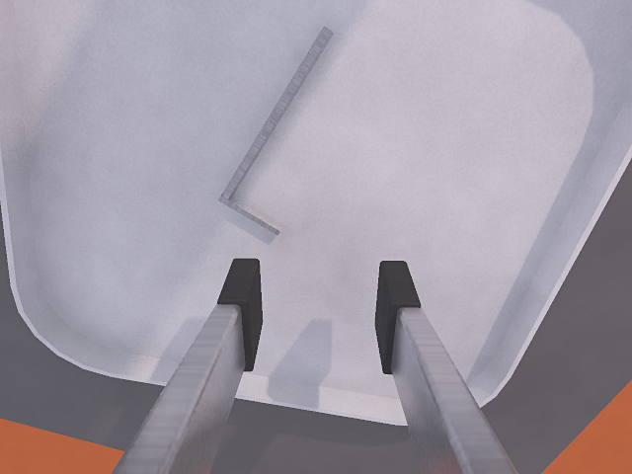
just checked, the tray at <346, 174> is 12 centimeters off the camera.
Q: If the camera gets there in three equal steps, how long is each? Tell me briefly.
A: It works out to 4 centimeters.
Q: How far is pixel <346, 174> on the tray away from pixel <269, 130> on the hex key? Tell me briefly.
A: It comes to 2.4 centimeters.
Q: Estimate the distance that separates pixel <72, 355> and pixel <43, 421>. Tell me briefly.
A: Straight line: 5.3 centimeters.
